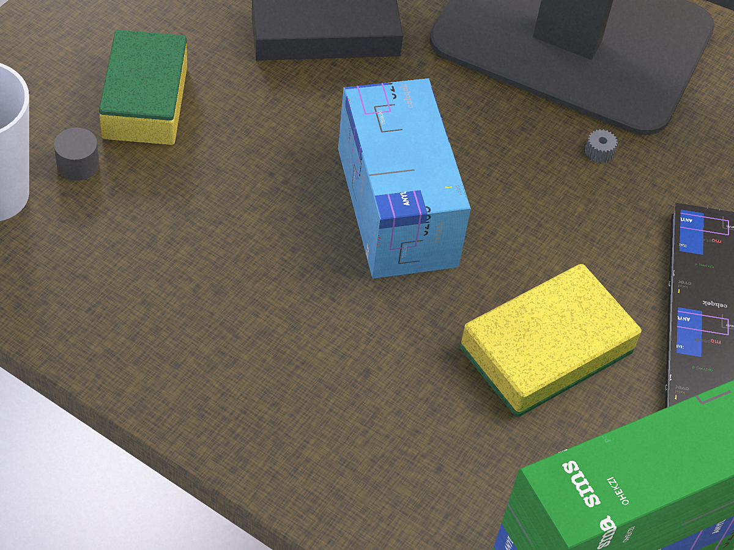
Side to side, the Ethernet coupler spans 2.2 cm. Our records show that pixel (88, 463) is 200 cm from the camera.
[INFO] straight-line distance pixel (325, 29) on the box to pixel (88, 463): 85.5 cm
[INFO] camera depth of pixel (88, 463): 200 cm
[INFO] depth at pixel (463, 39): 140.1 cm
